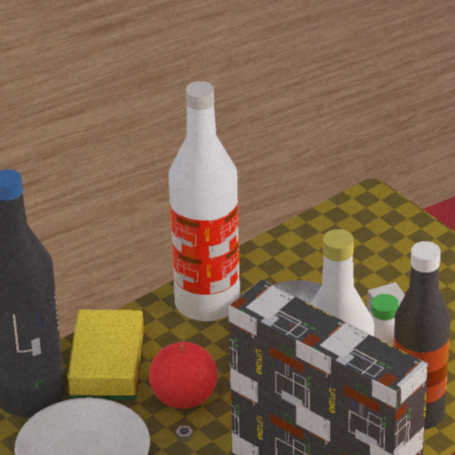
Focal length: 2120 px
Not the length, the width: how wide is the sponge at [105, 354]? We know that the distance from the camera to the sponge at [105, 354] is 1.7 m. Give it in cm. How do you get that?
Depth ≈ 170.0 cm (given)
Endpoints: (71, 353), (140, 356)
Apparent size = sqrt((140 - 71)^2 + (356 - 353)^2) = 69 px
Physical size = depth * apparent size / focal length = 170.0 * 69 / 2120 = 5.5 cm
